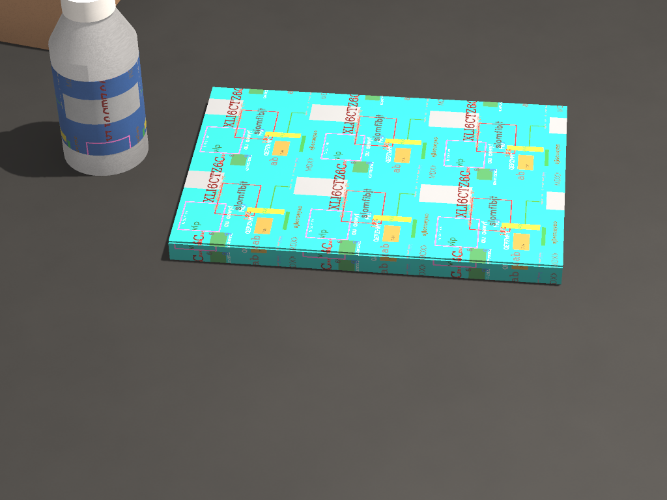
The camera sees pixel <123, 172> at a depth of 1051 mm.
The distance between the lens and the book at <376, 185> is 1017 mm.
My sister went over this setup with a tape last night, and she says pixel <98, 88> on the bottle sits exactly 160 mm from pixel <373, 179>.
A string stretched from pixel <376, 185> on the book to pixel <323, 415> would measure 168 mm.
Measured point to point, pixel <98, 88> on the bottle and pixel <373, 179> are 160 mm apart.
